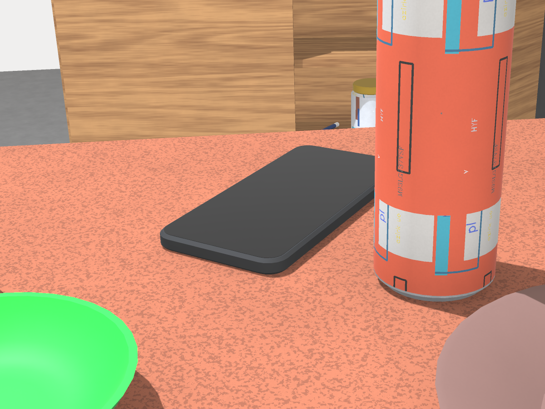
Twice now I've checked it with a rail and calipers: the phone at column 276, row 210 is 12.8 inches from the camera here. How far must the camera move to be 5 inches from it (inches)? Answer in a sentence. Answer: Going by the figure you gave, it's 7.8 inches.
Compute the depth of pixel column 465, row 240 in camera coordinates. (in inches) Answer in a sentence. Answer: That's 10.2 inches.
